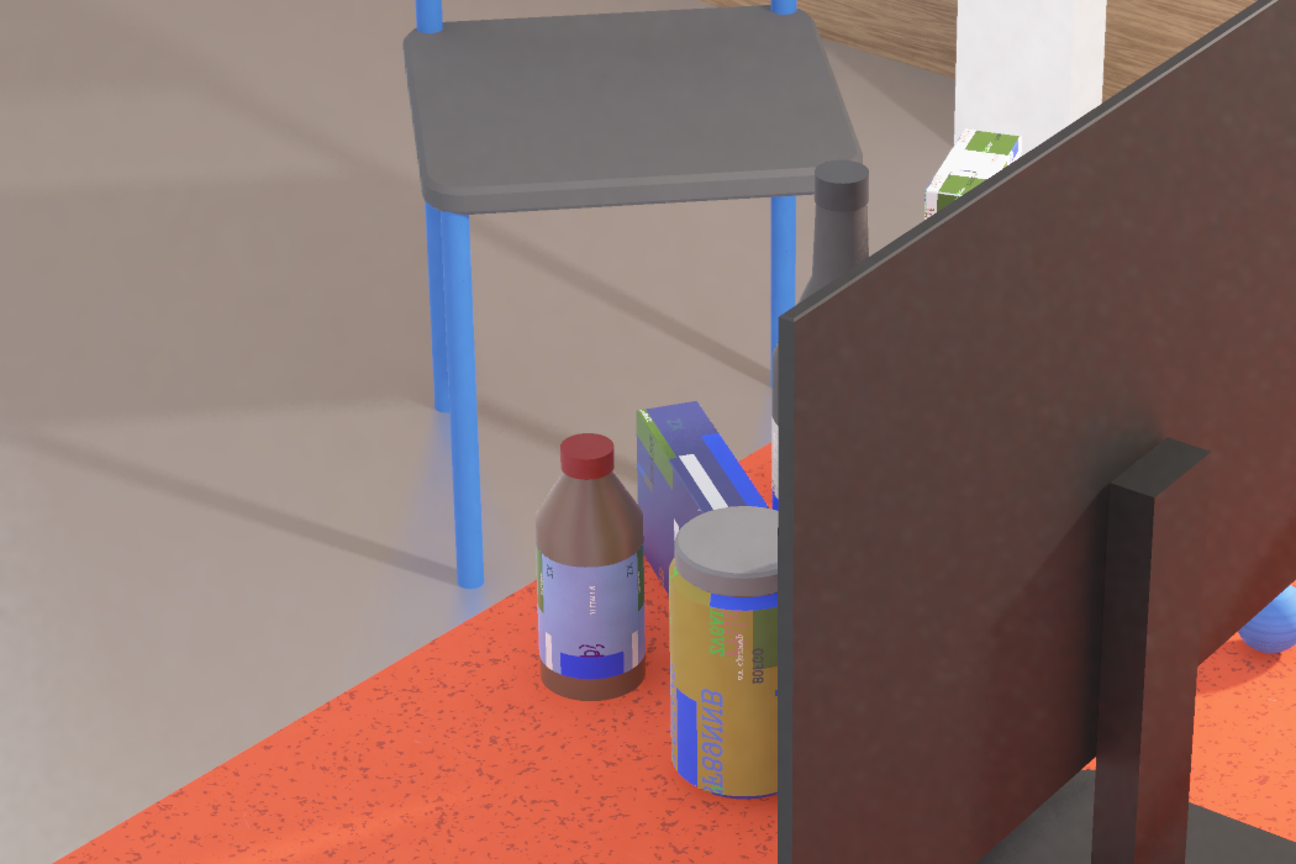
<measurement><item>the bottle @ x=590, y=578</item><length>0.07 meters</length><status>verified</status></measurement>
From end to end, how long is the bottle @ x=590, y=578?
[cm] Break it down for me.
Physical size ≈ 7.0 cm (your figure)
There's nothing to calculate: the length is 7.0 cm.
